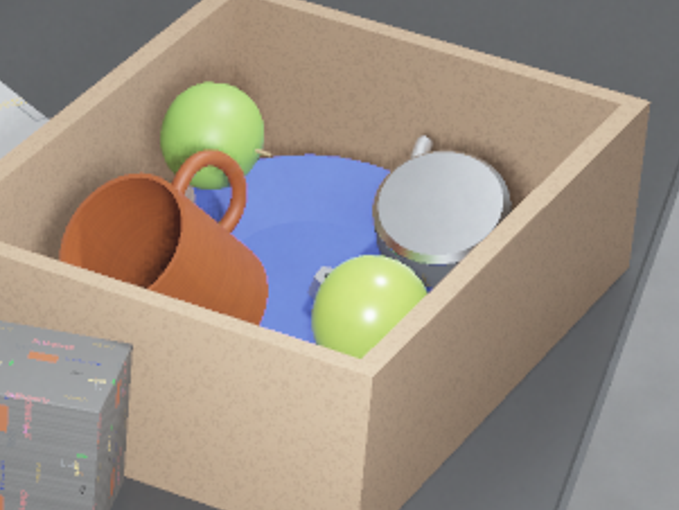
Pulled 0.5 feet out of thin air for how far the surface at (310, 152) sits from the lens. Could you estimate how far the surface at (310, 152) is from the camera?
About 9.6 feet
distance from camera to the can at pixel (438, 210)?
About 9 feet
